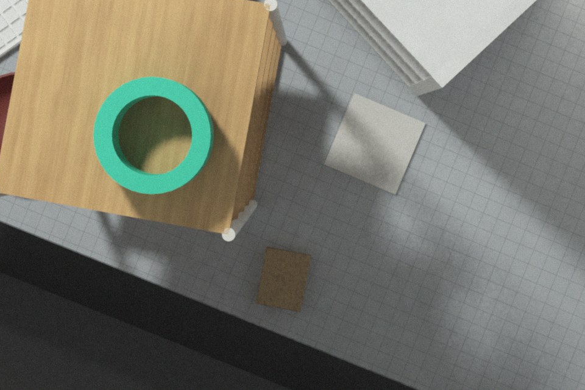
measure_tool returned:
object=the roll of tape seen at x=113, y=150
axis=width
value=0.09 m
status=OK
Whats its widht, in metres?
0.09
